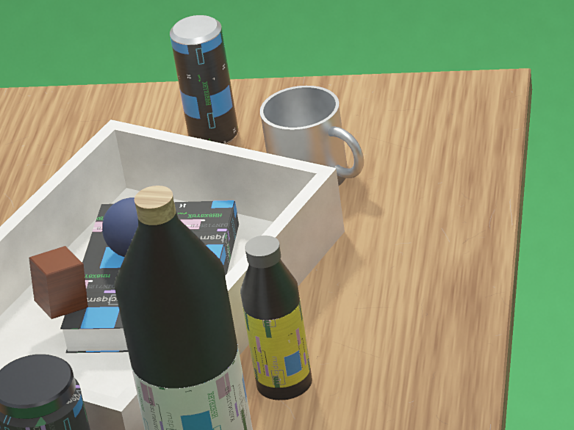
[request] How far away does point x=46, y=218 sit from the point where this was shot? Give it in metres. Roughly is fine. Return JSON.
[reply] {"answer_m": 2.2}
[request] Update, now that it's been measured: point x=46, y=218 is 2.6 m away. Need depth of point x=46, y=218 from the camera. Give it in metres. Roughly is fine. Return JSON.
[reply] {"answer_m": 2.6}
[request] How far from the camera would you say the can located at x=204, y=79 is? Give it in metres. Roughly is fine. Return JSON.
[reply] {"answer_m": 2.7}
